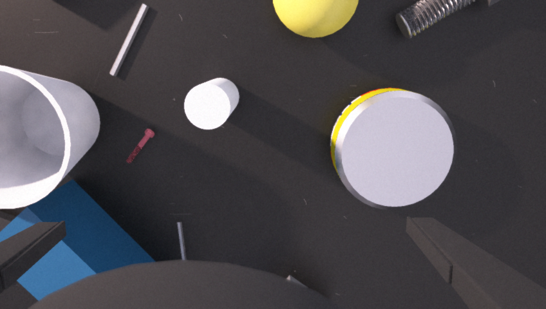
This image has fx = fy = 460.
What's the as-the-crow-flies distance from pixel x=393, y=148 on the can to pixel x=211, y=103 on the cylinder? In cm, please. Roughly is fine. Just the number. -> 13
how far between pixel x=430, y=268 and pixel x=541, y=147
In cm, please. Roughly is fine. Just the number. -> 13
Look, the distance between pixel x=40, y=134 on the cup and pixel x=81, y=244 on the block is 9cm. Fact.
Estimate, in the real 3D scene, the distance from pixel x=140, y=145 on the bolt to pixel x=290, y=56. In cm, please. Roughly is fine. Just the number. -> 12
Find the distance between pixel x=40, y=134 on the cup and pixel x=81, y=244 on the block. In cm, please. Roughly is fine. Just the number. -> 9
